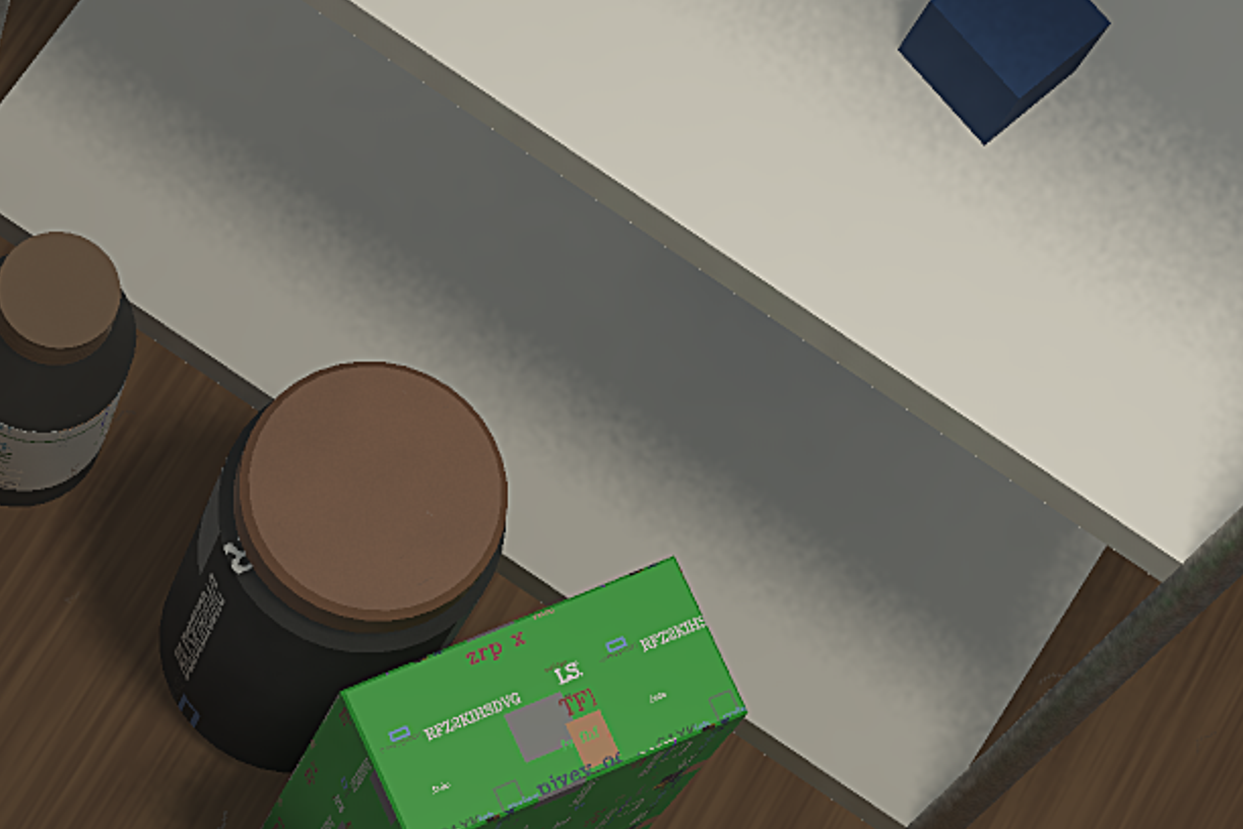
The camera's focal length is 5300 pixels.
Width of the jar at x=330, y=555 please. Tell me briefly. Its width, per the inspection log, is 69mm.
69mm, going by the figure you gave.

